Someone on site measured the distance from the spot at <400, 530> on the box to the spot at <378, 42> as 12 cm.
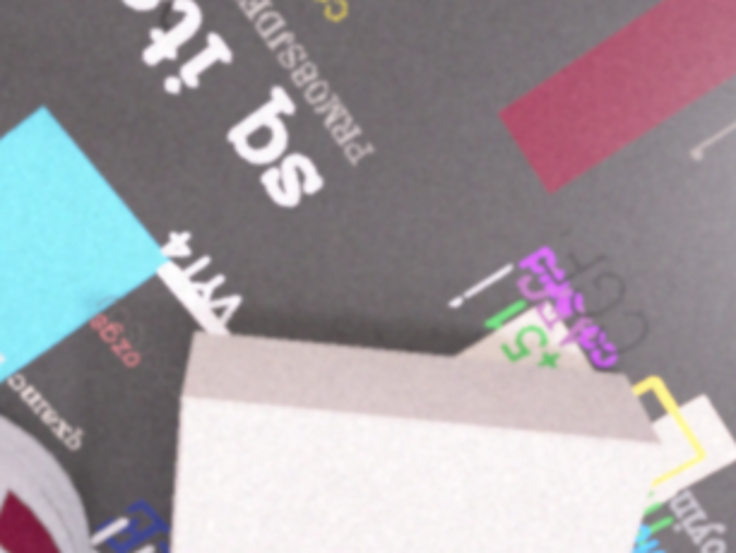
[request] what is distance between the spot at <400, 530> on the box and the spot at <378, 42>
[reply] 12 cm, as you mentioned.
